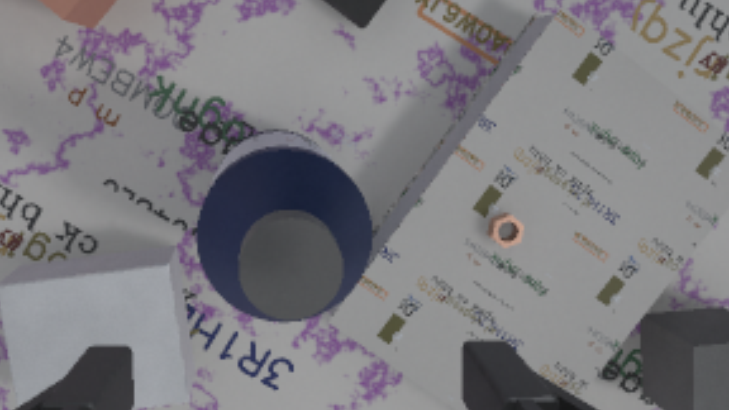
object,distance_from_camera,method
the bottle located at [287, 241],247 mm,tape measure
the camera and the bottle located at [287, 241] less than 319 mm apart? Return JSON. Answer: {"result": true}
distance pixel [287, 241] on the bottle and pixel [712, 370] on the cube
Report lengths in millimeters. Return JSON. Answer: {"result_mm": 290}
